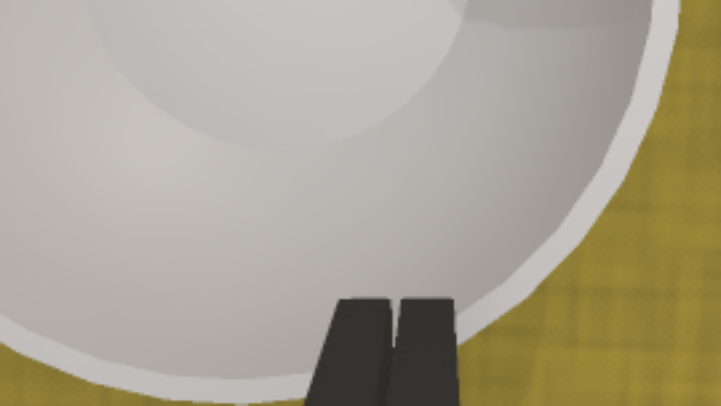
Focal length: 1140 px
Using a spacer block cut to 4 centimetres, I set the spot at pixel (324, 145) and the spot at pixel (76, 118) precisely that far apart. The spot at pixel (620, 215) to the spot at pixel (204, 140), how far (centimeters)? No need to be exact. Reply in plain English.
Straight-line distance, the spot at pixel (620, 215) to the spot at pixel (204, 140): 7 centimetres.
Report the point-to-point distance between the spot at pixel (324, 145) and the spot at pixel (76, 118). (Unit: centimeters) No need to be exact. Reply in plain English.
From the spot at pixel (324, 145) to the spot at pixel (76, 118) it is 4 centimetres.
